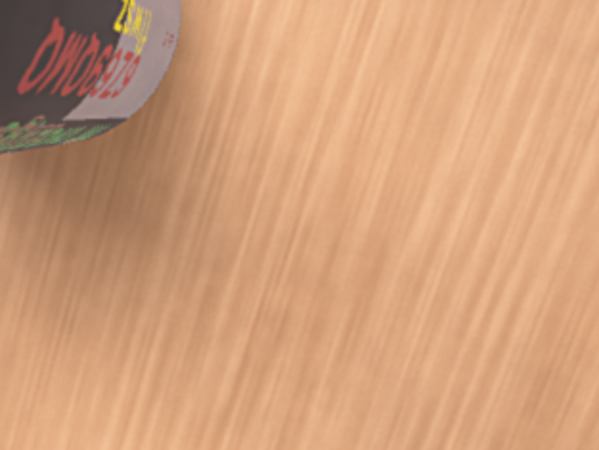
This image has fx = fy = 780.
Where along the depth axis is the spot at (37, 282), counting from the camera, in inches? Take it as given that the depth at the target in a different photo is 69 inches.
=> 6.3 inches
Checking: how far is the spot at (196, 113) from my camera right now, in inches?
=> 6.2 inches
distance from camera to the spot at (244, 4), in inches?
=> 6.1 inches
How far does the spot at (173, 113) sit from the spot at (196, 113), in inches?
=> 0.2 inches
